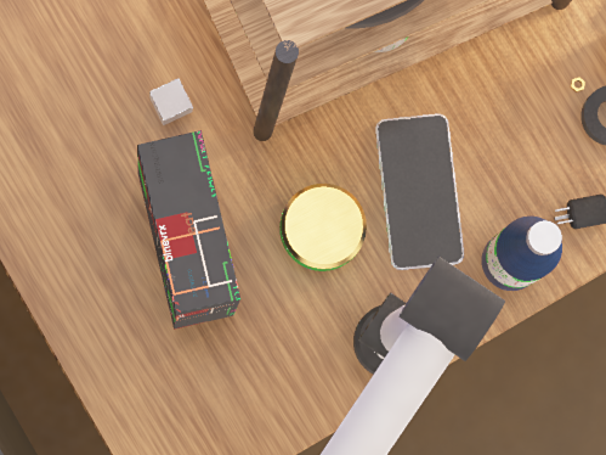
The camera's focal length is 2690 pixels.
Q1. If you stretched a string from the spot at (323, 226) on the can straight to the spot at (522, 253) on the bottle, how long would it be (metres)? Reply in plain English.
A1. The spot at (323, 226) on the can and the spot at (522, 253) on the bottle are 0.23m apart.

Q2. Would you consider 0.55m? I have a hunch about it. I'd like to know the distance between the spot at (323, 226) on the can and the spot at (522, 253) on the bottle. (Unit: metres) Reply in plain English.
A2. Measured in 3D, the distance from the spot at (323, 226) on the can to the spot at (522, 253) on the bottle is 0.23m.

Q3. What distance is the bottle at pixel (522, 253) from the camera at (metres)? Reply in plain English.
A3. Seen from the camera, the bottle at pixel (522, 253) lies at a depth of 2.54m.

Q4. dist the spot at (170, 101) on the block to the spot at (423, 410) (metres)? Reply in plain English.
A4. The distance from the spot at (170, 101) on the block to the spot at (423, 410) is 1m.

